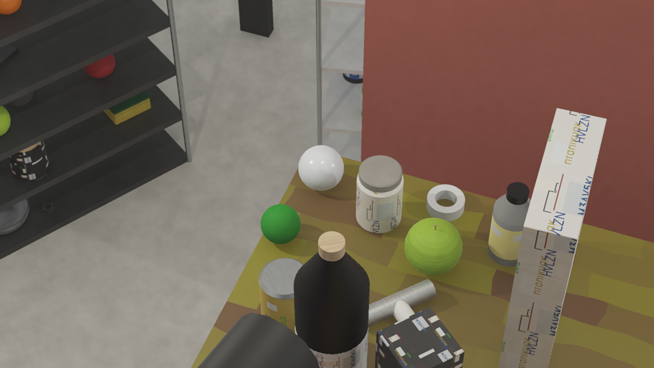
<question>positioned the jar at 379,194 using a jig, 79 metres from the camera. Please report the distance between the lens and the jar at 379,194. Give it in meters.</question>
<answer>It looks closer to 1.72 metres, so I'd double-check that 79 metres.</answer>
